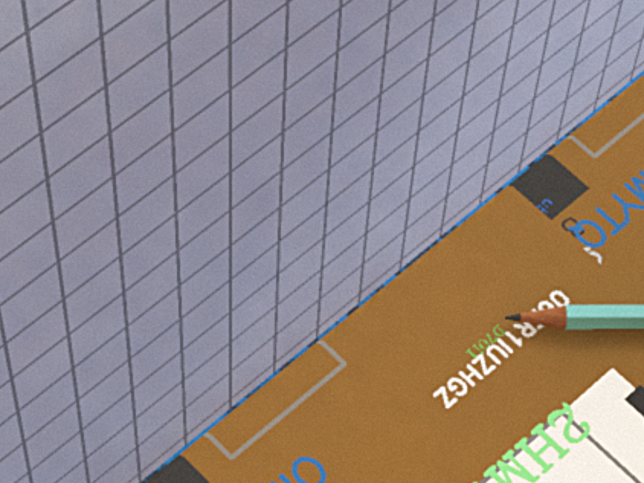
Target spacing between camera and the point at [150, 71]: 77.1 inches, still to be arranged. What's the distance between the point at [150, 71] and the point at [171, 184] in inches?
Approximately 4.7 inches.
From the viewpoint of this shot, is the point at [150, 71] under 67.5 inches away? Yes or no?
Yes.
